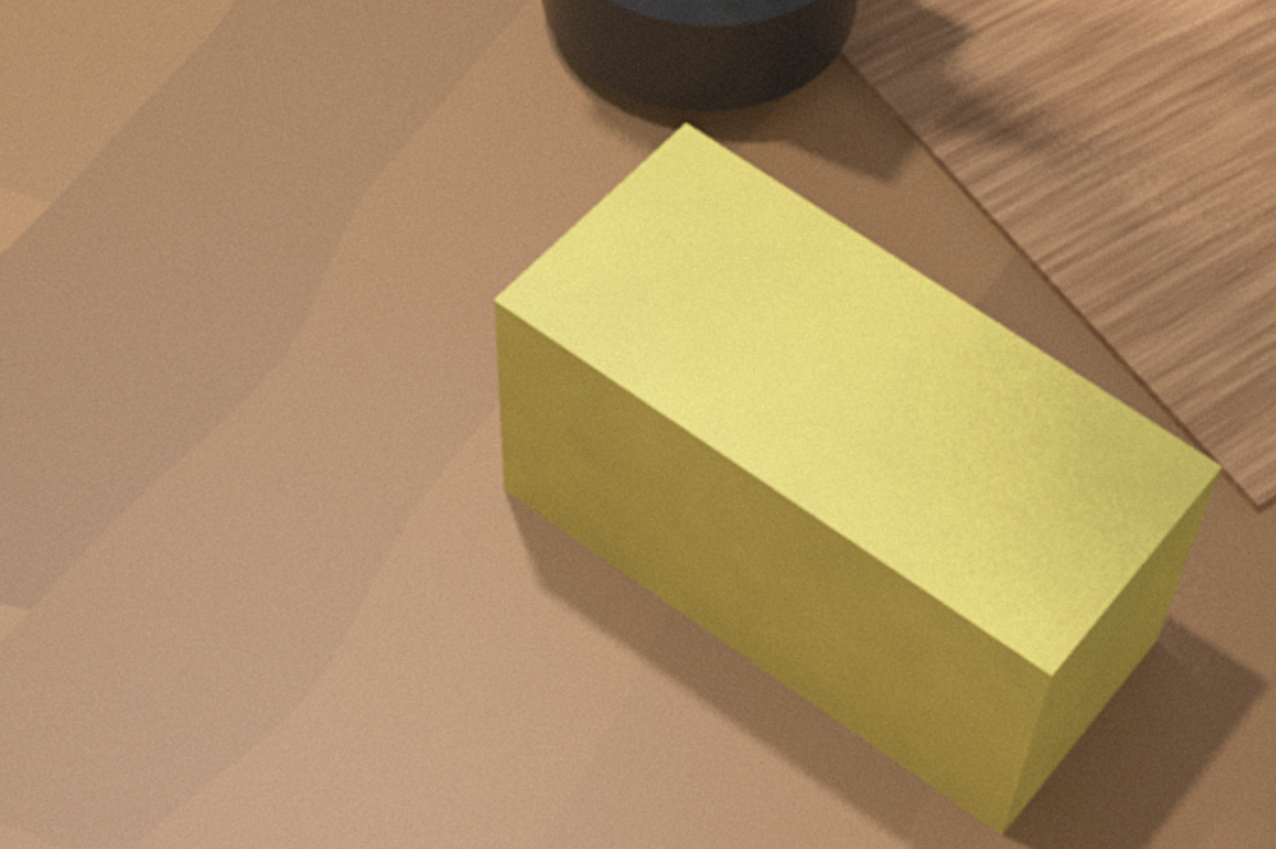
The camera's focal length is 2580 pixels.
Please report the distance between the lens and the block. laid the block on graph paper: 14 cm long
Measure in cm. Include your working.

Actual span = 14.0 cm, as given
Opposite edges: (543, 256), (1134, 666)
Span in pixels = sqrt((1134 - 543)**2 + (666 - 256)**2) = 719 px
Depth = focal length * actual span / span in pixels = 2580 * 14.0 / 719 = 50.2 cm
